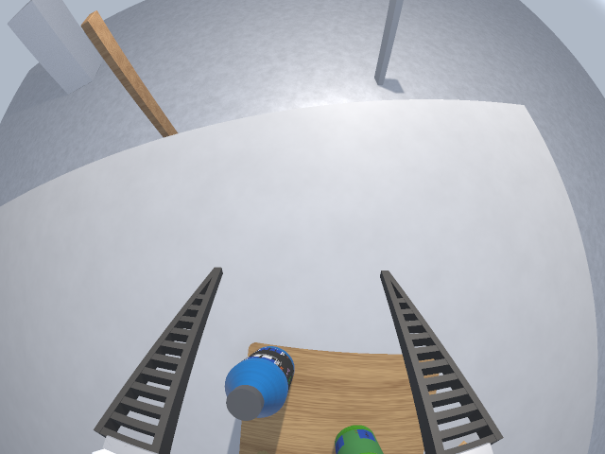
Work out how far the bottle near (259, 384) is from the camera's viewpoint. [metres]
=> 0.206
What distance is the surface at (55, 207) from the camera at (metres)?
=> 0.421
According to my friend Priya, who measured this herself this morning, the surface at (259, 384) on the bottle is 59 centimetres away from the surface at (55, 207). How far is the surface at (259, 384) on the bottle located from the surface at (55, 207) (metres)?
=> 0.59
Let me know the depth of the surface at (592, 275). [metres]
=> 1.07
